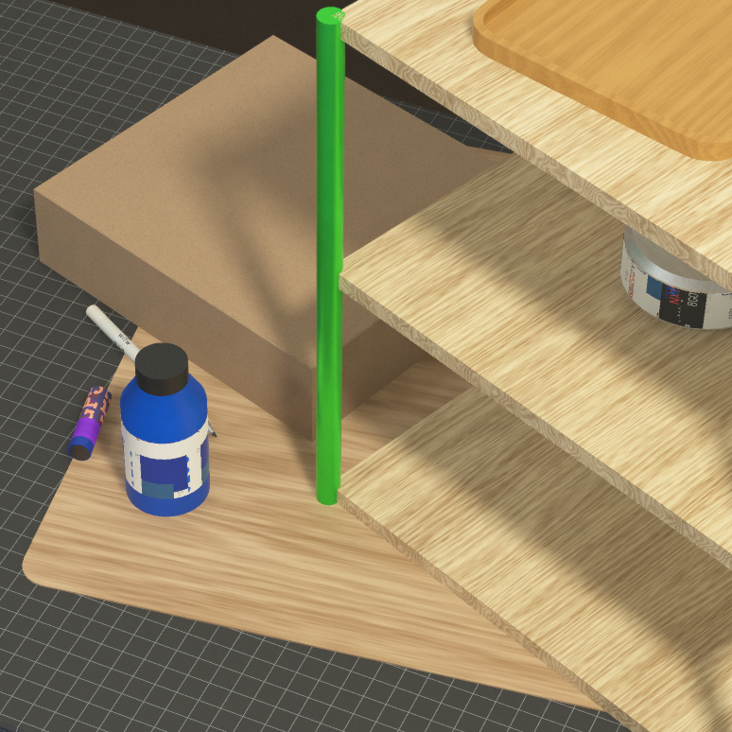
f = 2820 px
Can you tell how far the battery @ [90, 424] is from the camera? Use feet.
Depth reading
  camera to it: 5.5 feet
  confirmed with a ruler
5.5 feet

